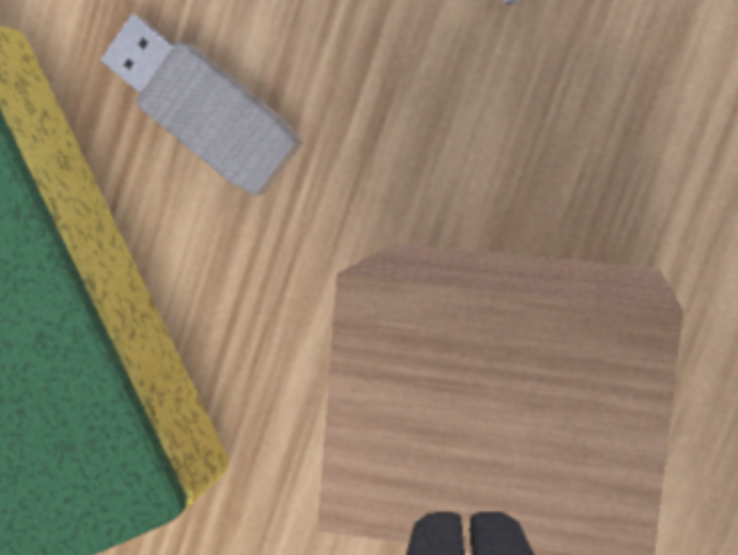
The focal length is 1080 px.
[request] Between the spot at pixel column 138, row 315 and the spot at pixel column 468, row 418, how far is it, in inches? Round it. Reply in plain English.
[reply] About 3 inches.
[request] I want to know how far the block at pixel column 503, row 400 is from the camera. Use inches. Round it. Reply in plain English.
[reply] Estimated at 7 inches.
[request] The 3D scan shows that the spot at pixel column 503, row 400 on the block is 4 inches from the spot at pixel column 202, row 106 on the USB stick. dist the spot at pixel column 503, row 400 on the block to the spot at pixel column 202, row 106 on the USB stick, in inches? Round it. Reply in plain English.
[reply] 4 inches, going by the figure you gave.
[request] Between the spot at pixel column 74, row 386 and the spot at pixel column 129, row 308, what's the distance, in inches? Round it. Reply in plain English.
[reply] Straight line: 1 inch.
